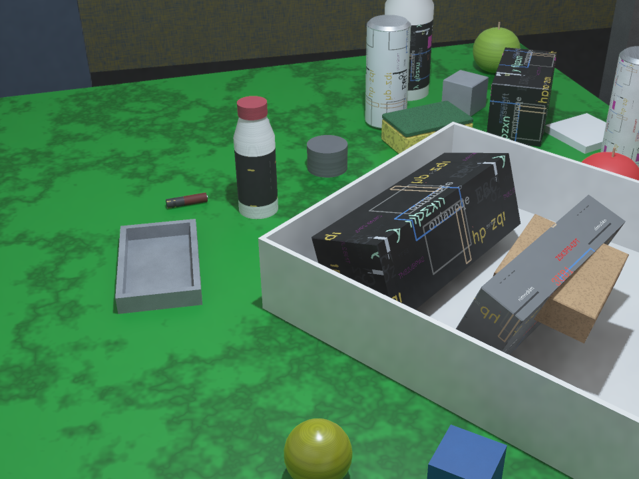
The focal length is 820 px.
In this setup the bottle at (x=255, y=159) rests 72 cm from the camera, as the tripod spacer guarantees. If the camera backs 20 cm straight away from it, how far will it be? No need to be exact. 92 cm
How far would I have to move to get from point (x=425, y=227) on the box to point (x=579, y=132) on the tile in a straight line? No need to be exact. Around 35 cm
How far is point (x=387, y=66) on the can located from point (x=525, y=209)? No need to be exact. Around 22 cm
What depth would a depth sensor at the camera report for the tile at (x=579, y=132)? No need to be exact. Around 88 cm
